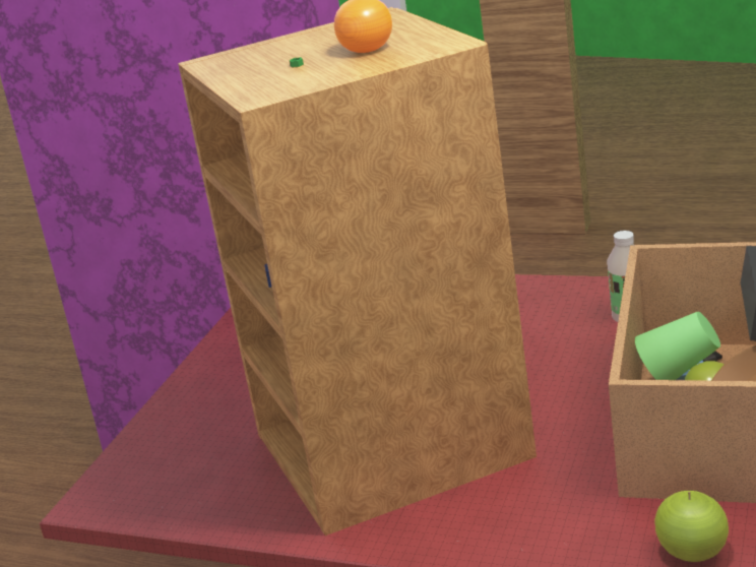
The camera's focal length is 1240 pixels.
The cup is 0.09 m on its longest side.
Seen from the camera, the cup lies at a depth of 1.47 m.
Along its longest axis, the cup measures 0.09 m.
